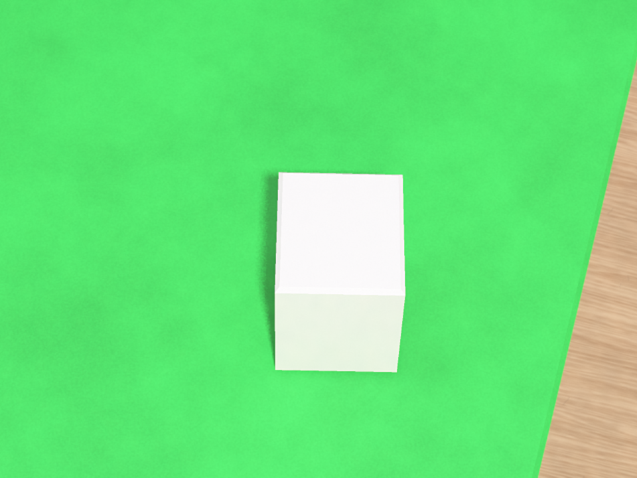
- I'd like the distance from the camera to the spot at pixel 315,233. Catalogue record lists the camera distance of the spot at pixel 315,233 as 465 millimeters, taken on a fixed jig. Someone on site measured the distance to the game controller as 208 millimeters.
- It's 465 millimeters.
